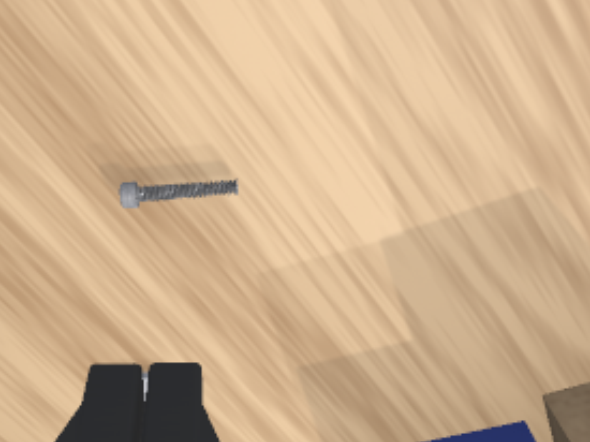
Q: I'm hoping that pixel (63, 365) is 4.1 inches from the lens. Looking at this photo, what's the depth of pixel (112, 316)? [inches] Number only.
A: 6.9
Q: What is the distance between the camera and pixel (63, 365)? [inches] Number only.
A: 7.2
